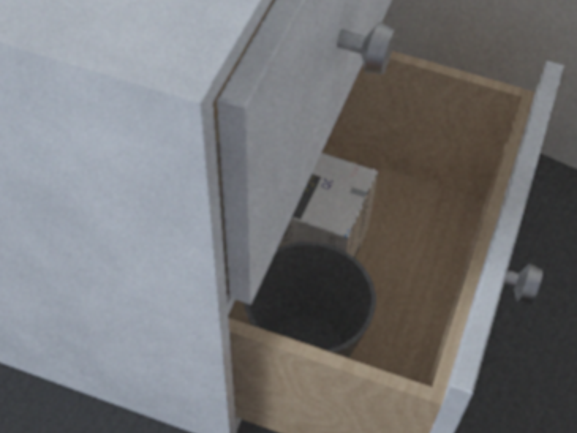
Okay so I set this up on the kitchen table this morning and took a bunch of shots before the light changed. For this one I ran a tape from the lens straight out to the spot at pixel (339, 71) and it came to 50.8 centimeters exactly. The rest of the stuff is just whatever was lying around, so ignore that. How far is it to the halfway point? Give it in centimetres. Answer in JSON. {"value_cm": 25.4}
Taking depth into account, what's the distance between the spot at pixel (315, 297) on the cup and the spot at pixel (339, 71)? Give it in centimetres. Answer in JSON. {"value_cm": 19.2}
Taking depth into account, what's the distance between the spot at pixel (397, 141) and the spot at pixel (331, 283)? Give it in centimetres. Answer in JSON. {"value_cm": 15}
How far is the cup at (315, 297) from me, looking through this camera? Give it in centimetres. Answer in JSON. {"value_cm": 63.7}
